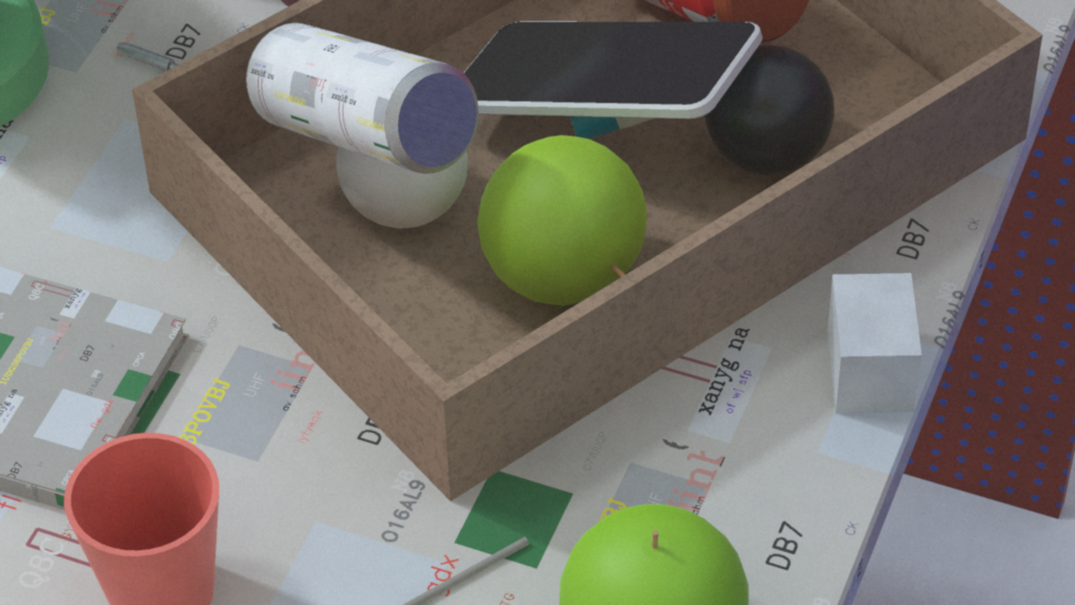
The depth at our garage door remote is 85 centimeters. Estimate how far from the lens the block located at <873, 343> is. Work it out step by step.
Actual size ≈ 4.5 cm
Edge pixels: (829, 344), (920, 342)
Size in the image = √((920 - 829)² + (344 - 342)²) = 91 px
Focal length ≈ 2840 px
Distance = focal length × actual size / size in the image = 2840 × 4.5 / 91 = 140.4 cm
